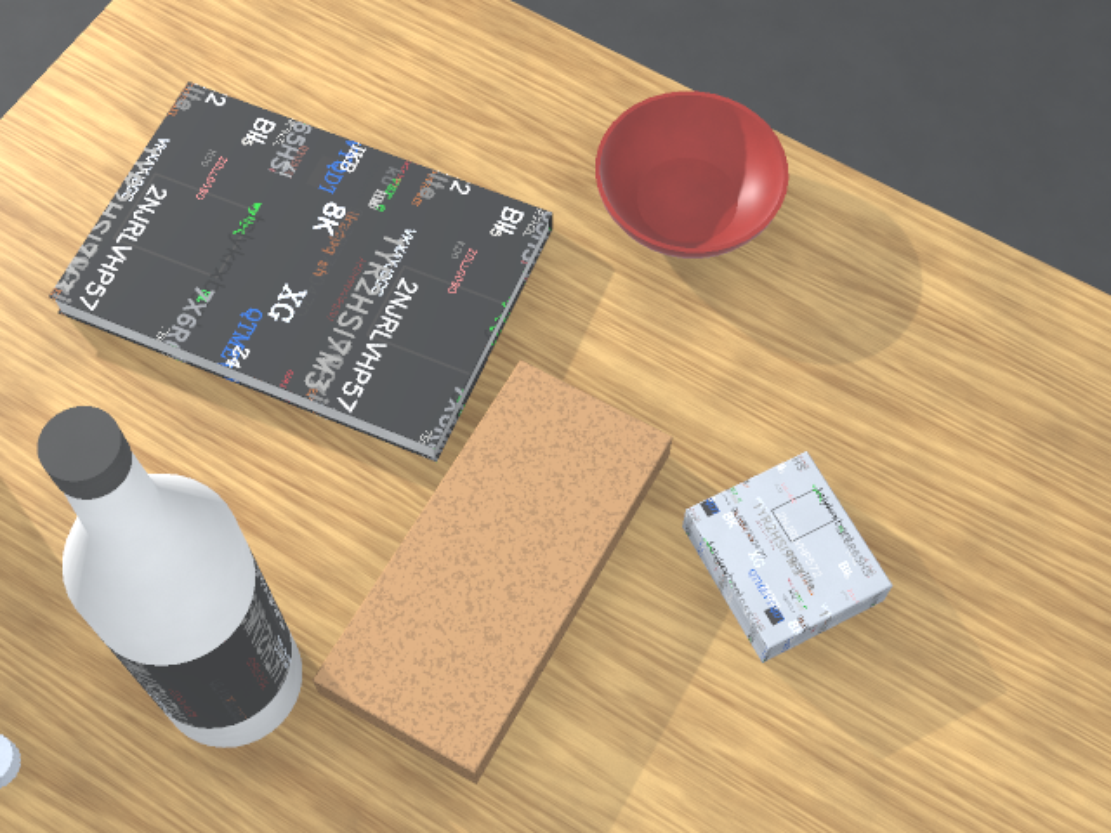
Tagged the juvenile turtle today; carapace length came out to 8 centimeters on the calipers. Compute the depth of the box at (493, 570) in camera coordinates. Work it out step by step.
Physical size ≈ 21.7 cm
Endpoints: (393, 734), (591, 396)
Size in the image = √((591 − 393)² + (734 − 396)²) = 392 px
Focal length ≈ 1550 px
Depth = focal length × physical size / size in the image = 1550 × 21.7 / 392 = 85.8 cm
